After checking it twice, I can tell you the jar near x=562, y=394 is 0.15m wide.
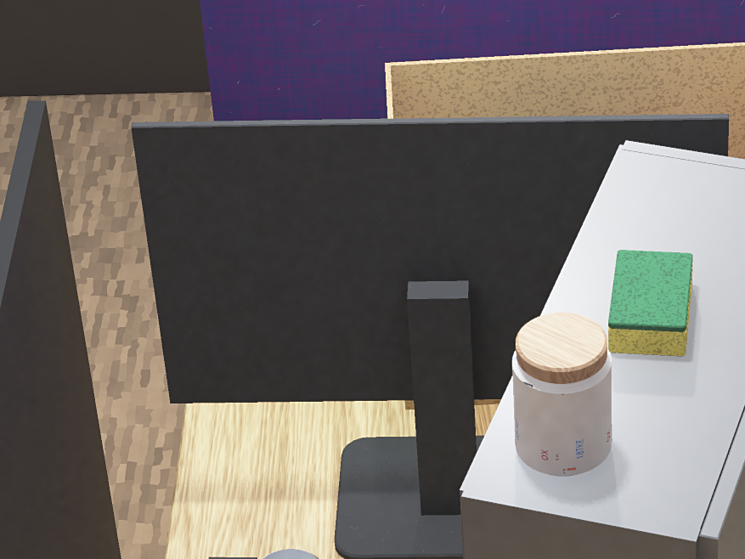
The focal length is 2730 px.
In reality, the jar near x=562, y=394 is 0.15m wide.
